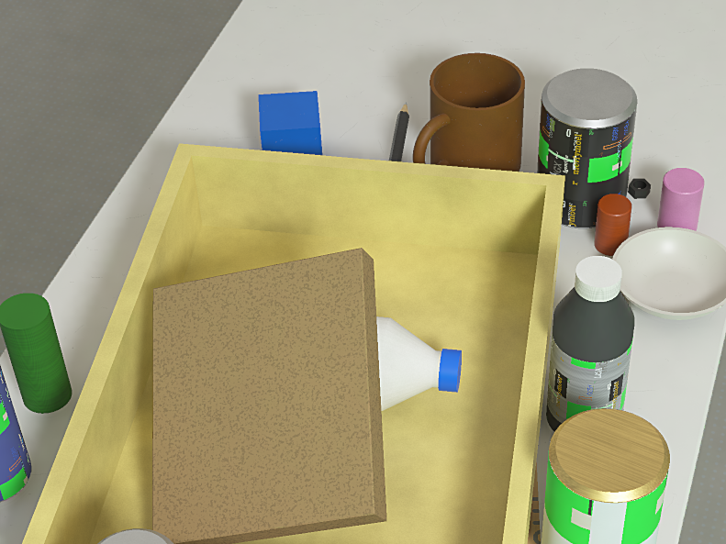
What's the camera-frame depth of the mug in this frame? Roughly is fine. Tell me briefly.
The depth is 1.2 m.
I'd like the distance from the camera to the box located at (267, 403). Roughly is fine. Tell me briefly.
About 0.98 m from the camera.
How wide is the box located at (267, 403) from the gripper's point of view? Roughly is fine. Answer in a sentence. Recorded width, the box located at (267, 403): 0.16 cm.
About 0.16 m, going by the photo. Is 0.16 cm a typo?
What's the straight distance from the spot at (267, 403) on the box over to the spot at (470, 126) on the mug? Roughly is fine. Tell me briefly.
Estimated: 0.33 m.
